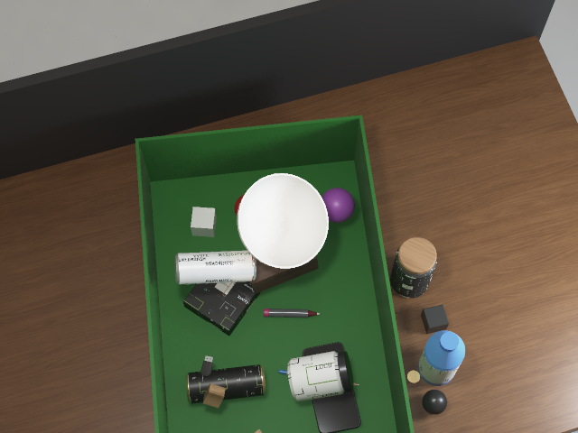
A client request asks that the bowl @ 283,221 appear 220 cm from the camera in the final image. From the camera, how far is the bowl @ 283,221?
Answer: 184 cm, roughly.
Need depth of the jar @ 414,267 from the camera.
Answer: About 179 cm.
